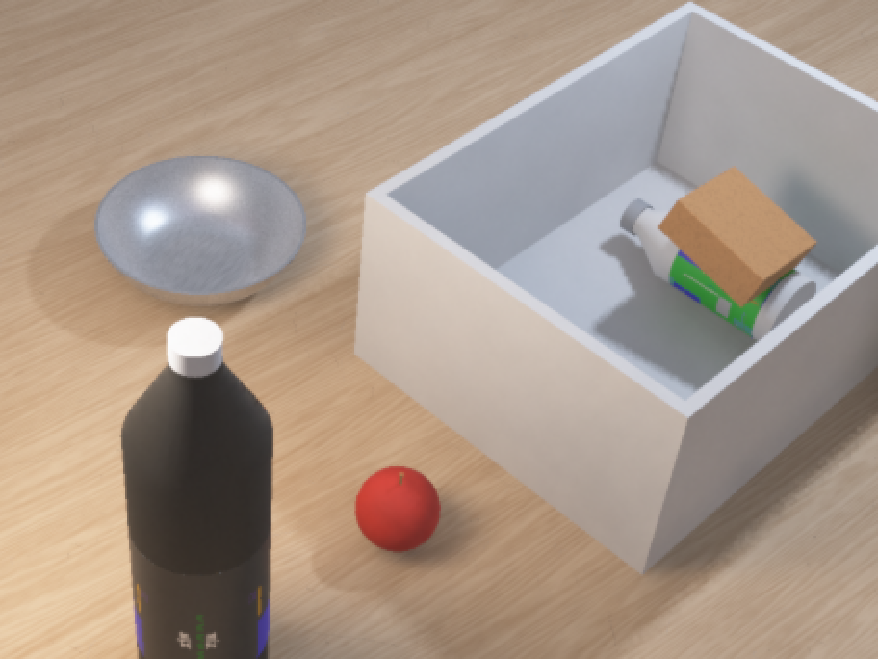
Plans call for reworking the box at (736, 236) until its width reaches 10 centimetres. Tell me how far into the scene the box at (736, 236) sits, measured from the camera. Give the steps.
Actual size ~ 9.7 cm
Opposite edges: (691, 191), (780, 276)
Size in the image = sqrt((780 - 691)**2 + (276 - 191)**2) = 123 px
Focal length ~ 1590 px
Depth = focal length * actual size / size in the image = 1590 * 9.7 / 123 = 125.4 cm
